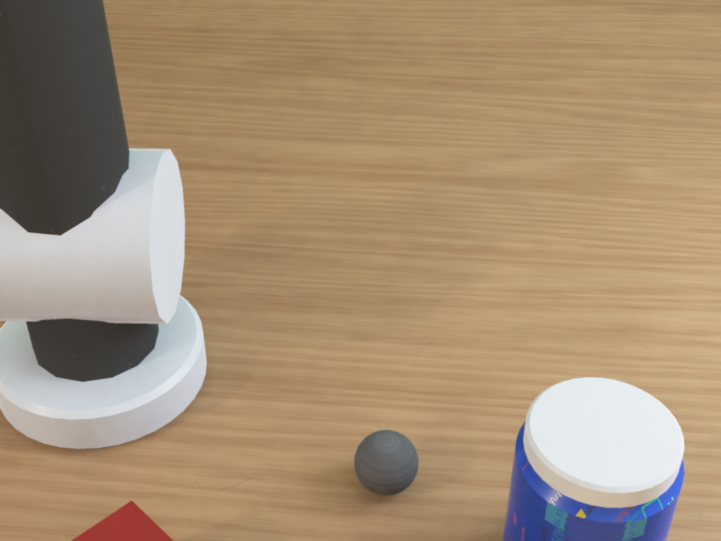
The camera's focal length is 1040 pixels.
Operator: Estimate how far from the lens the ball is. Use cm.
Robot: 62.3 cm
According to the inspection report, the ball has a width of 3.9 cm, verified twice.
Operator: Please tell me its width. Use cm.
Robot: 3.9 cm
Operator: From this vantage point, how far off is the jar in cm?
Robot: 51.2 cm
